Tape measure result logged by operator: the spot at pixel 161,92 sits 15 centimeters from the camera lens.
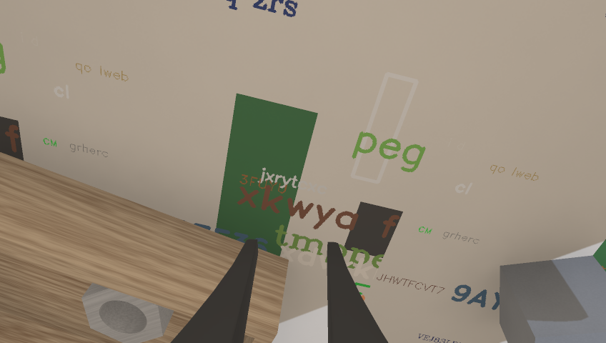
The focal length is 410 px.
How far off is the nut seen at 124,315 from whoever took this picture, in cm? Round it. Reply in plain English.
Relative to the camera, the nut seen at 124,315 sits at a depth of 20 centimeters.

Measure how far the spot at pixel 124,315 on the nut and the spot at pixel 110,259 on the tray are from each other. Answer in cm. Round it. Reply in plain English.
The 3D distance between the spot at pixel 124,315 on the nut and the spot at pixel 110,259 on the tray comes to 6 centimeters.

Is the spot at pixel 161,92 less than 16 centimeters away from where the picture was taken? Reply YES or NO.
YES

